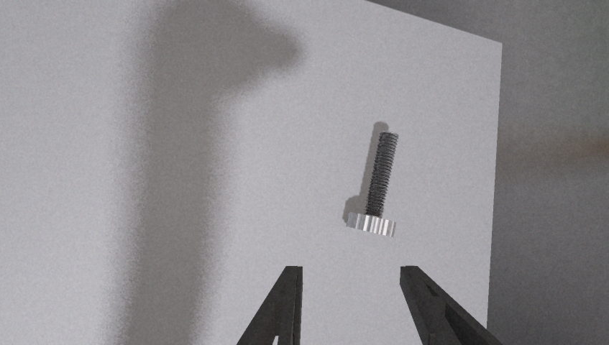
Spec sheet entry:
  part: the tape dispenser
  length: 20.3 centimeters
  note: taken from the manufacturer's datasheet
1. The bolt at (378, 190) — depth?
about 38.6 centimeters
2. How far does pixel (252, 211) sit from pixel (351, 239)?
about 11.3 centimeters
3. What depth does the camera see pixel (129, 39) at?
about 31.8 centimeters
